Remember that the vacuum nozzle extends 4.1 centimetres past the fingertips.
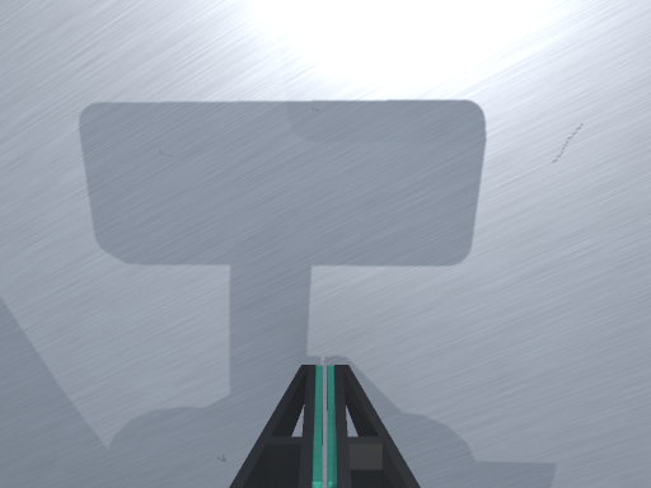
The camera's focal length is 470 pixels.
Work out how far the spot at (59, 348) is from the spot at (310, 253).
Approximately 6.5 centimetres

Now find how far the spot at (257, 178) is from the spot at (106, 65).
Approximately 3.4 centimetres

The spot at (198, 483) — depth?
Approximately 12.5 centimetres

